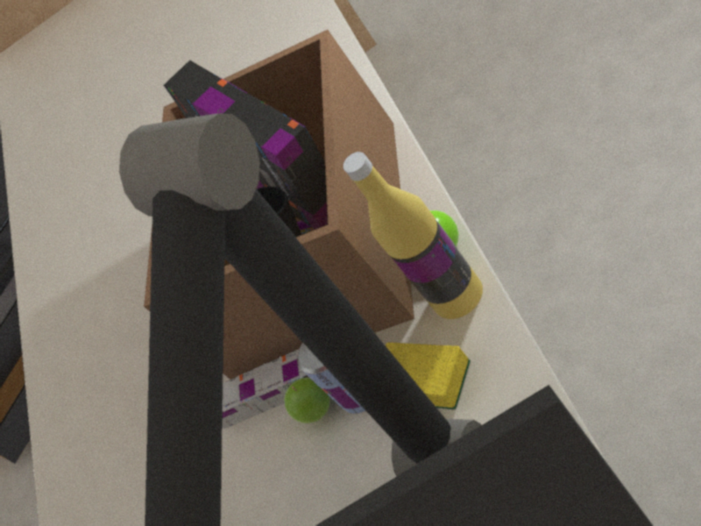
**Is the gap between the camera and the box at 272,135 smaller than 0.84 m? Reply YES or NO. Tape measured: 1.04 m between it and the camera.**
NO.

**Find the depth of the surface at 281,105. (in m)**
The depth is 1.24 m.

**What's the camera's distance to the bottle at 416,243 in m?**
The depth is 0.98 m.

